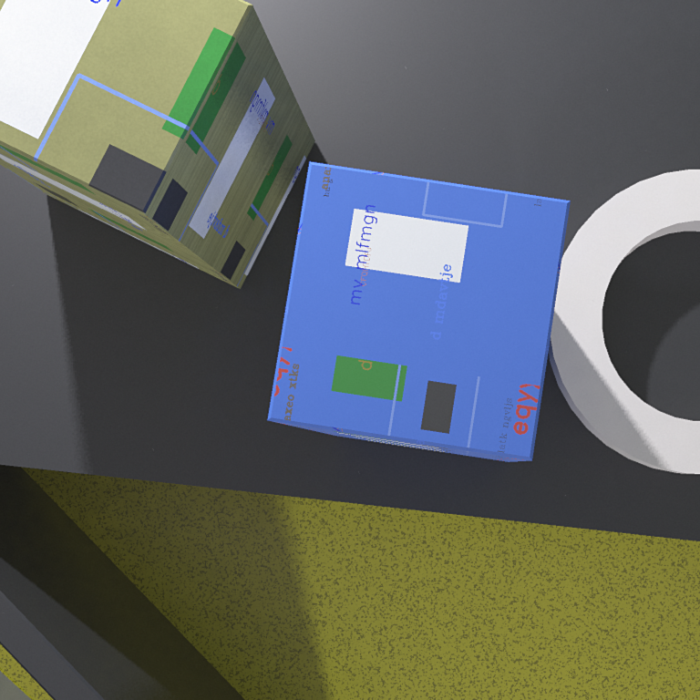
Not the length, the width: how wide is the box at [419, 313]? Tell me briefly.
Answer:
That'd be about 6.7 centimeters.
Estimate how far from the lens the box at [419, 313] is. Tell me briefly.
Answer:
Around 36.1 centimeters.
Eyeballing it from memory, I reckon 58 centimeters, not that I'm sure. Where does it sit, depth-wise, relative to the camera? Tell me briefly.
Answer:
Estimated at 36.1 centimeters.
